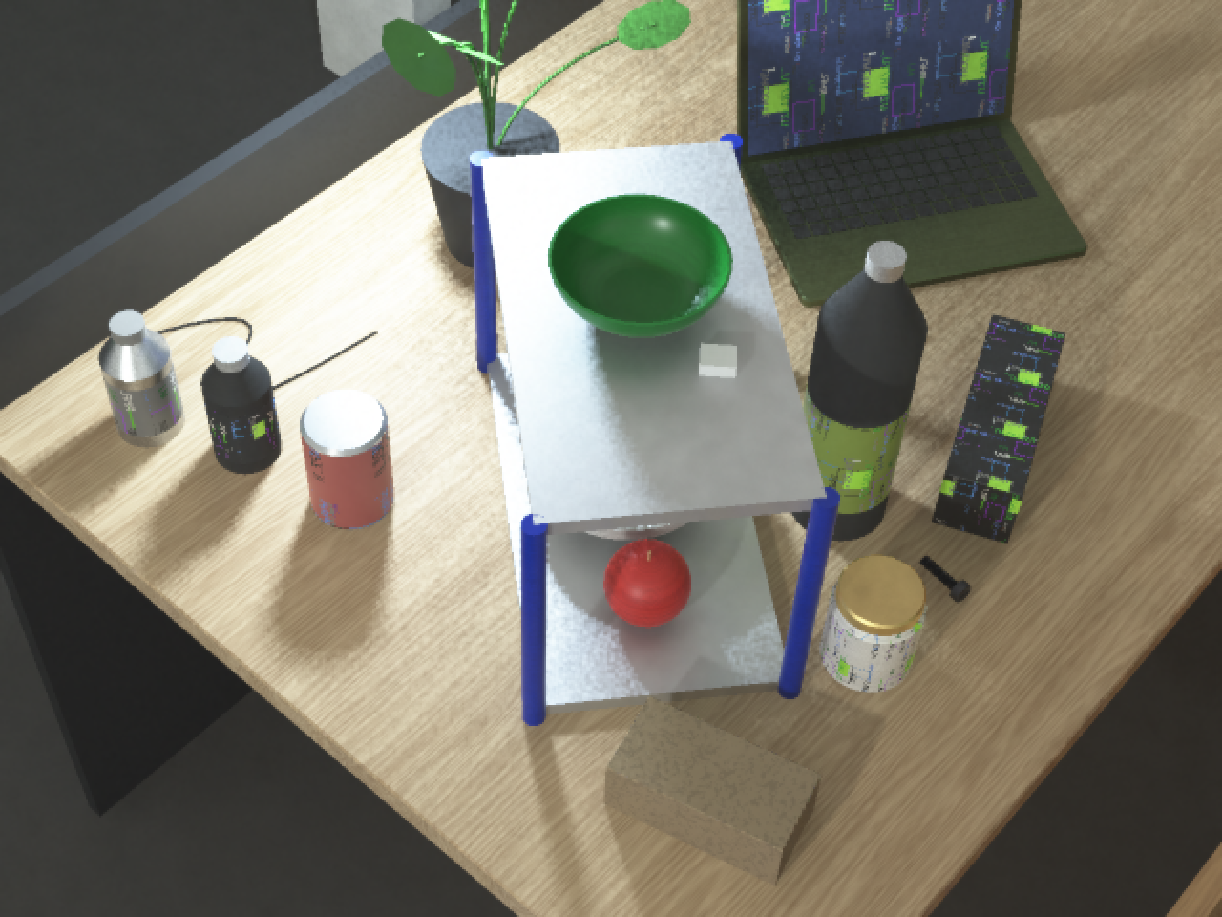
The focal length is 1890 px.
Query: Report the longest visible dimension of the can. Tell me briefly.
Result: around 0.12 metres
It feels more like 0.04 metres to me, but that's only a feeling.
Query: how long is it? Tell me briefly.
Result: Approximately 0.12 metres.
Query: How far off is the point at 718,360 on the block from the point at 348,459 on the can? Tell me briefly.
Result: That's roughly 0.34 metres.
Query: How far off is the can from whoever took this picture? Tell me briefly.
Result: The depth is 1.58 metres.
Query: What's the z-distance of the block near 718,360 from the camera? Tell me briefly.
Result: Approximately 1.43 metres.
